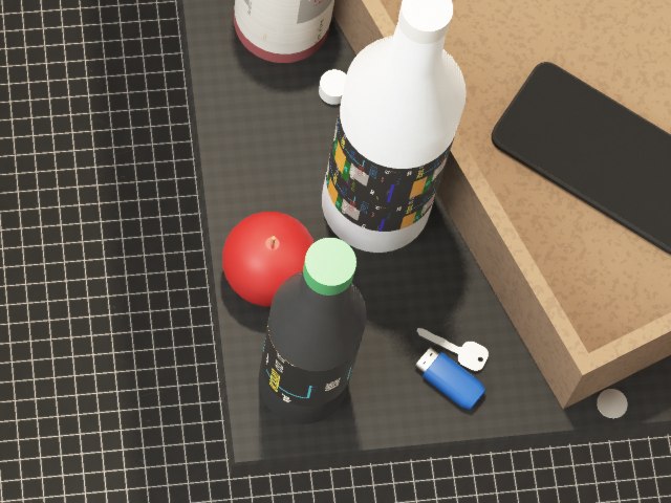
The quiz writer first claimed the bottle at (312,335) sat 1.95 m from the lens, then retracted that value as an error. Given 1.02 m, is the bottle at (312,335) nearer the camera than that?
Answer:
Nope
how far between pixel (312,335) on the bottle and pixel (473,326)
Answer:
0.21 m
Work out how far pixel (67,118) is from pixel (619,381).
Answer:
1.03 m
